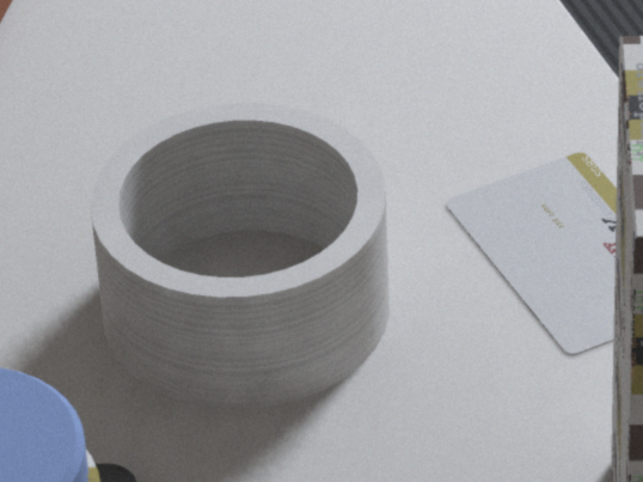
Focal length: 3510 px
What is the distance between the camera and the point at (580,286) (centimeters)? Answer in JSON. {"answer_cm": 114.2}
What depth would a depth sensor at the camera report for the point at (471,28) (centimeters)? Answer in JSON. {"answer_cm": 124.7}
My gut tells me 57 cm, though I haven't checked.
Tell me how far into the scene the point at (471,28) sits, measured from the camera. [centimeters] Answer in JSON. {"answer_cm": 124.7}
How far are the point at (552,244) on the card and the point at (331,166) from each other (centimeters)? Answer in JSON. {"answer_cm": 8.1}
